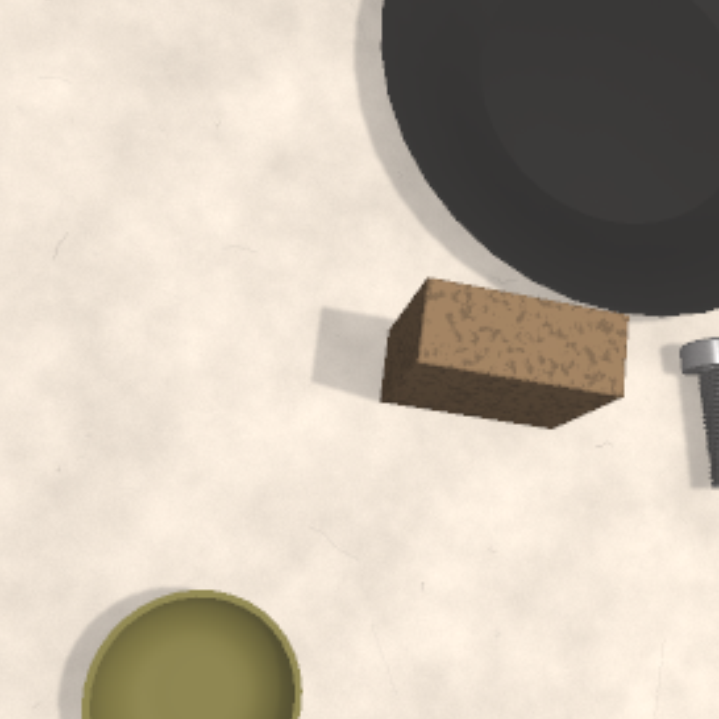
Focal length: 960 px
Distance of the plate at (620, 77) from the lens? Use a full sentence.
Measured from the camera, the plate at (620, 77) is 51.5 cm away.
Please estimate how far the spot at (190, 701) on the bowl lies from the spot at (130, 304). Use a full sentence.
The spot at (190, 701) on the bowl and the spot at (130, 304) are 17.8 cm apart.
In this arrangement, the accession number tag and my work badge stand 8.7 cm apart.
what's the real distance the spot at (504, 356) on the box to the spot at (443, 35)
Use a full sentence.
Going straight from the spot at (504, 356) on the box to the spot at (443, 35) covers 20 cm.
